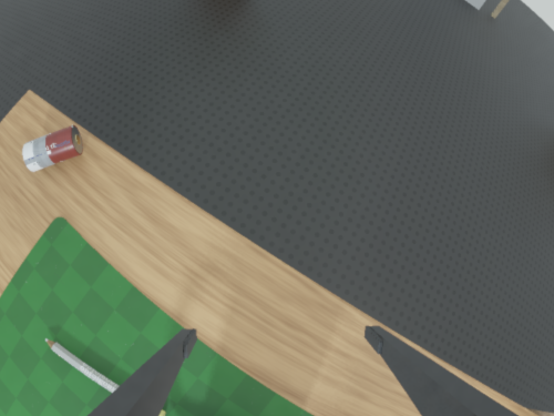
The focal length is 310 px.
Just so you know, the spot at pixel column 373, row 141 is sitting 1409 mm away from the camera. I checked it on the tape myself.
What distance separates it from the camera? 1409 mm
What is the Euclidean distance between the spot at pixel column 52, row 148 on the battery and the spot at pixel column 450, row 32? about 2709 mm
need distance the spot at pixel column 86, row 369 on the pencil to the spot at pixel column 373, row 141 about 1427 mm
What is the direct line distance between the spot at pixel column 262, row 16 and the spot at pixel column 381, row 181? about 1215 mm
